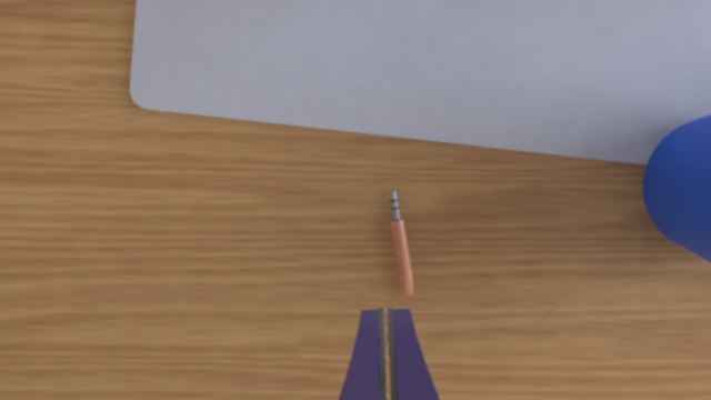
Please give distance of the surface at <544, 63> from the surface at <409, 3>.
Roughly 6.9 cm.

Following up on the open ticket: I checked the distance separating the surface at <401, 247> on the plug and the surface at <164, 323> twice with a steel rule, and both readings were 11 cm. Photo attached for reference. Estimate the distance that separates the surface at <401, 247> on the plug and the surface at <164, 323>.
11 cm, going by the figure you gave.

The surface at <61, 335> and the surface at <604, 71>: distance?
It comes to 26.7 cm.

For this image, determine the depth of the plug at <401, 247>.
24.1 cm from the camera.

